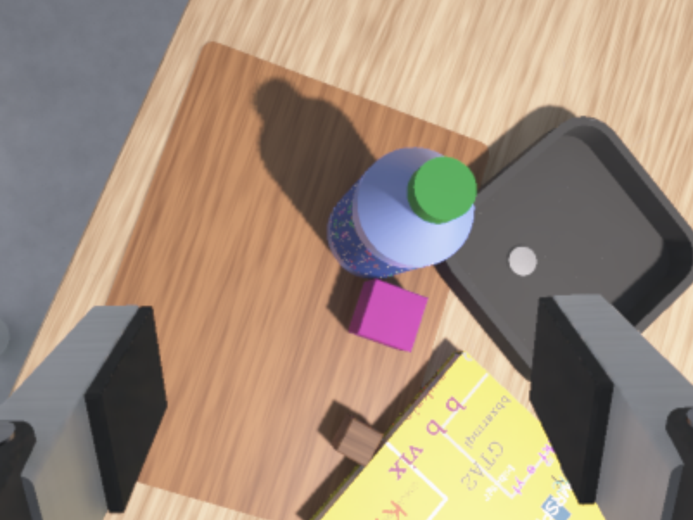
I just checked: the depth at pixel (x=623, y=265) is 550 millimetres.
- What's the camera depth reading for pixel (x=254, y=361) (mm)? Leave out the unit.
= 491
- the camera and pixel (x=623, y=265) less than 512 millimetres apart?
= No
